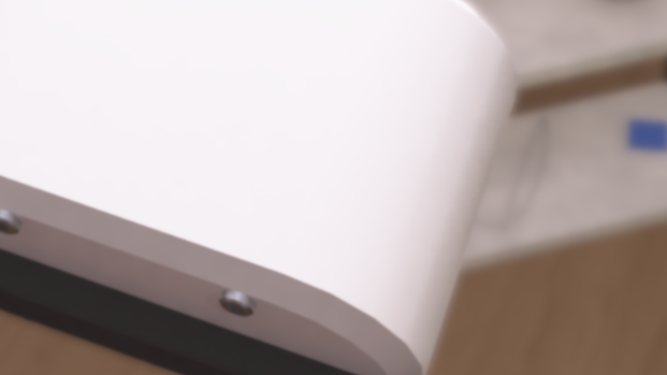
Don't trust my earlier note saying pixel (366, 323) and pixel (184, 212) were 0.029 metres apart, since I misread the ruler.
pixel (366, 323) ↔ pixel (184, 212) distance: 0.028 metres.
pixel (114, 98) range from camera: 0.212 metres.
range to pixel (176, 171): 0.208 metres.
